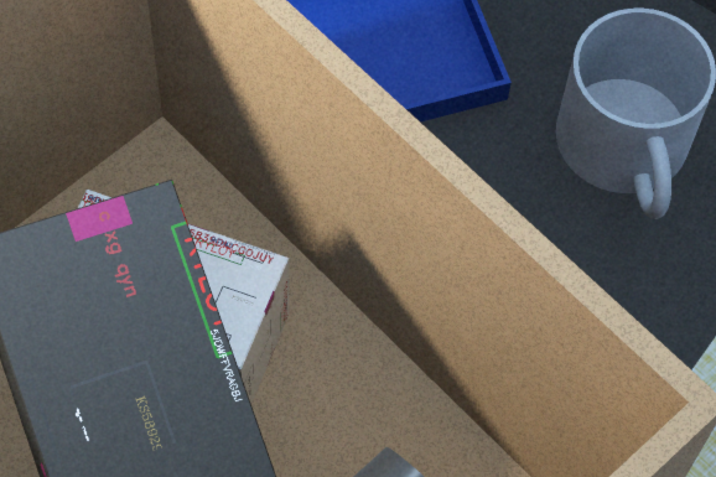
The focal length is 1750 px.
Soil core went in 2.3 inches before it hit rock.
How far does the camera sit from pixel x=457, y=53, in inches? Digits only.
43.5

